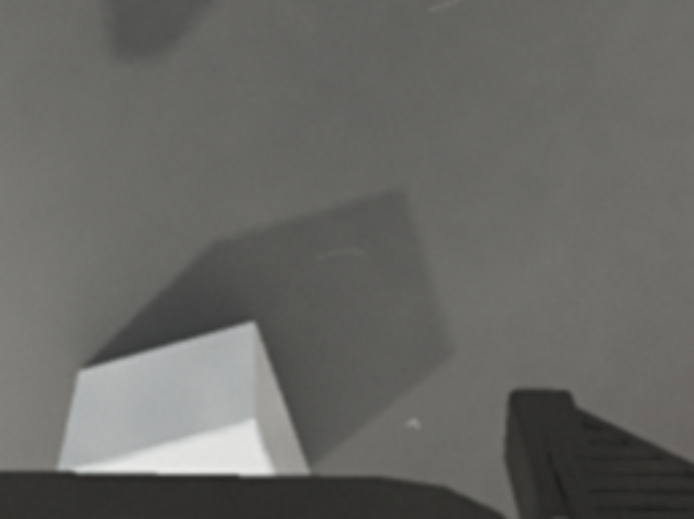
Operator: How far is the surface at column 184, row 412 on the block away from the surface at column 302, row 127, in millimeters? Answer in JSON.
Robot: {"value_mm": 45}
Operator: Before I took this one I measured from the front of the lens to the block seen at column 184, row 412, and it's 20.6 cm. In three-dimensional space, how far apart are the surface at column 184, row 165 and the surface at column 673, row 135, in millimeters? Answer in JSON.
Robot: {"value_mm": 73}
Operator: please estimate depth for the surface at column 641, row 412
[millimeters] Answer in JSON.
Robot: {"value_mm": 236}
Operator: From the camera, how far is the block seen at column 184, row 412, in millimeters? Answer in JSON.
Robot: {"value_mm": 206}
